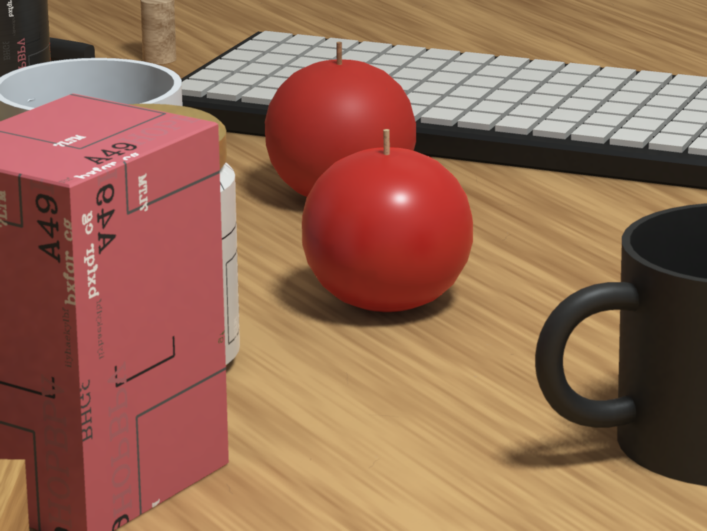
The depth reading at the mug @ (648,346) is 97.4 centimeters.
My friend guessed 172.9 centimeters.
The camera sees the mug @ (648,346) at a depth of 97.4 centimeters.
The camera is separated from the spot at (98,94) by 117 centimeters.
